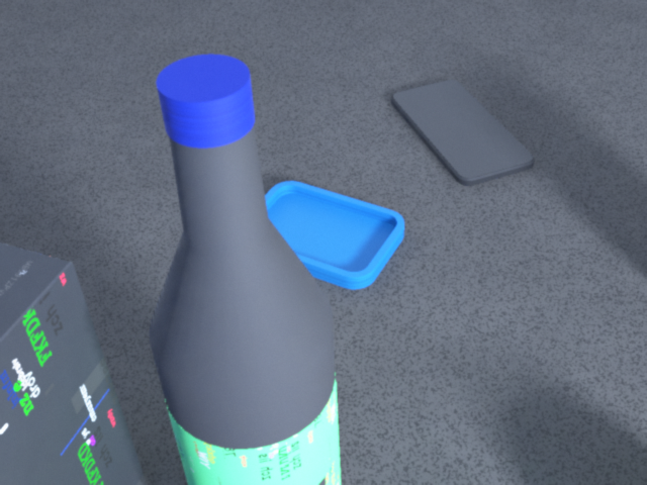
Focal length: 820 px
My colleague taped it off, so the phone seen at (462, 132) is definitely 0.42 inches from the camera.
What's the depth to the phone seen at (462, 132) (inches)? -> It looks closer to 29 inches, so I'd double-check that 0.42 inches.
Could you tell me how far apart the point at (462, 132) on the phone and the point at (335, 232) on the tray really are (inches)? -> 7 inches
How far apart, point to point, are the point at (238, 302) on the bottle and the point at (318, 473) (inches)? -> 4 inches
